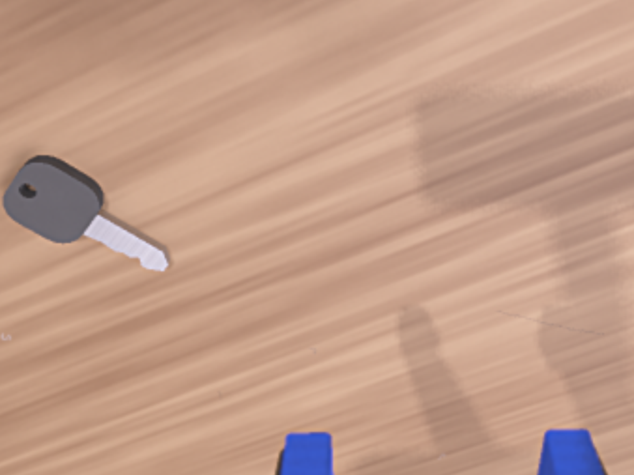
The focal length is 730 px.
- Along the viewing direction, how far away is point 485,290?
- 19 centimeters
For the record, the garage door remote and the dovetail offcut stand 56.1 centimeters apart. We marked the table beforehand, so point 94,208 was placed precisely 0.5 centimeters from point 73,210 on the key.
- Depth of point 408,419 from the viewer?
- 22.2 centimeters
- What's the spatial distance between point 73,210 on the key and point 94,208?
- 0.5 centimeters
